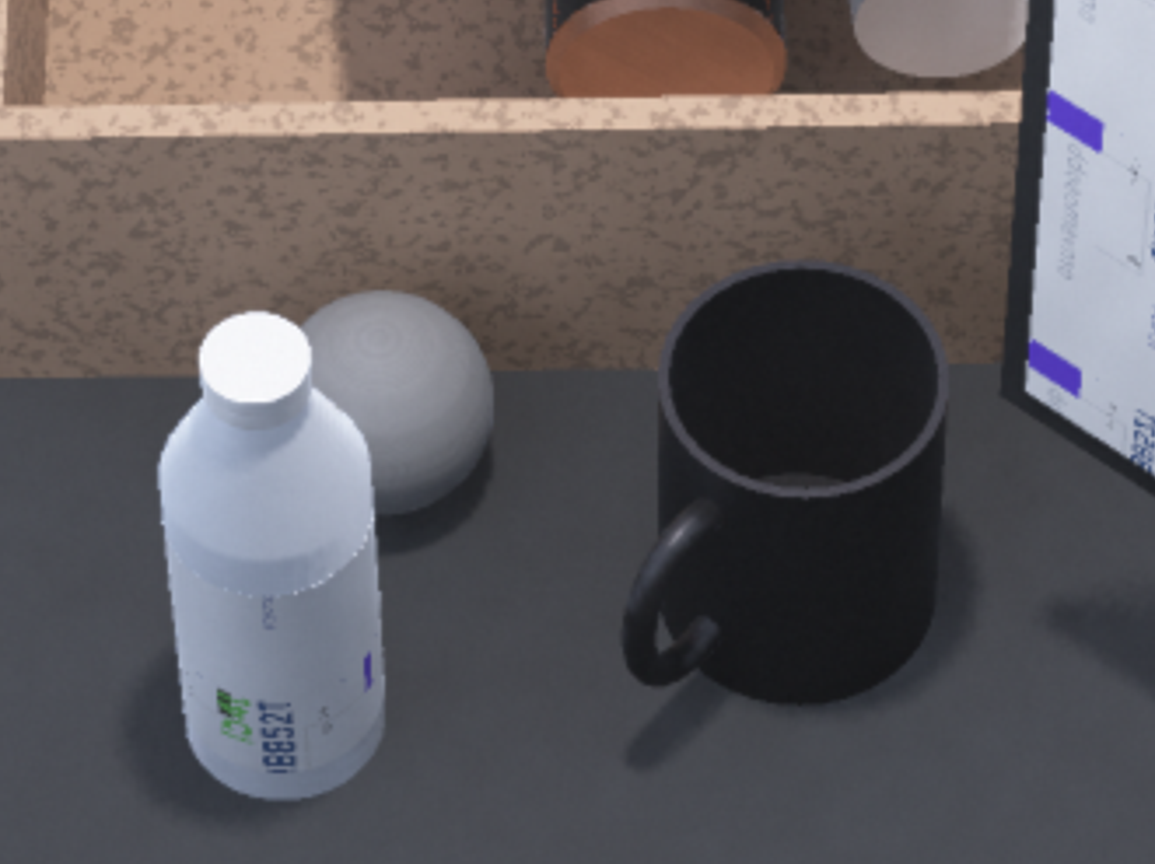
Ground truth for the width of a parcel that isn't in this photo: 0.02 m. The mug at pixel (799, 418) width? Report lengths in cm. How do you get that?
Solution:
Depth ~ 188.6 cm
Opposite edges: (659, 463), (940, 501)
Span in pixels = sqrt((940 - 659)**2 + (501 - 463)**2) = 284 px
Focal length ~ 6620 px
Actual span = depth * span in pixels / focal length = 188.6 * 284 / 6620 = 8.1 cm
